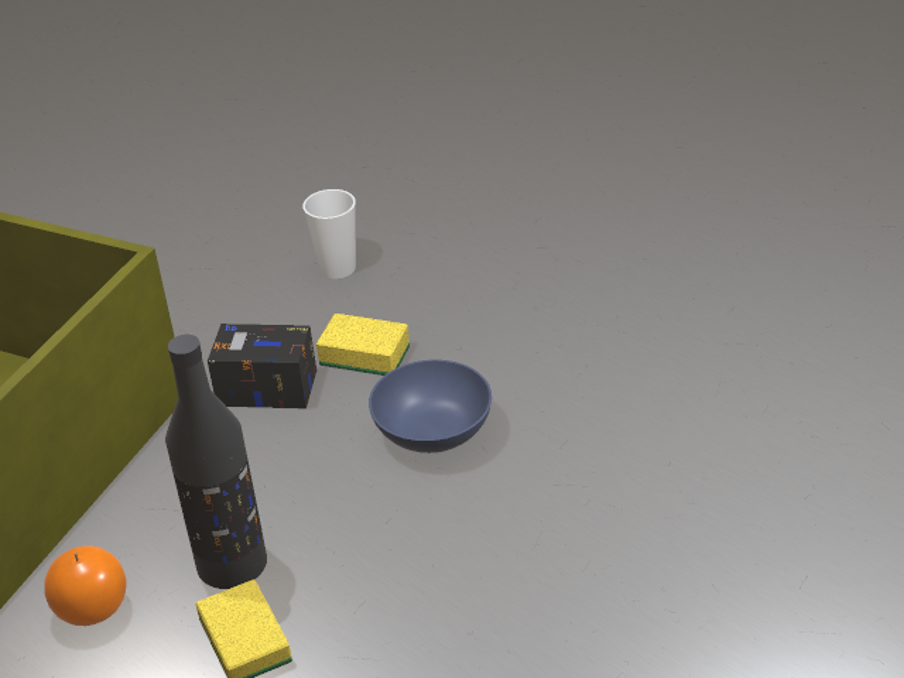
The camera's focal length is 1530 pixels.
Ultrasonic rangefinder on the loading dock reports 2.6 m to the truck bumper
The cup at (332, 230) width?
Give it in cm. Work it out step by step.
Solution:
Depth ≈ 198.8 cm
Edges: (310, 233), (355, 233)
Size in pixels = 355 − 310 = 45 px
True size = depth × size in pixels ÷ focal length = 198.8 × 45 ÷ 1530 = 5.8 cm
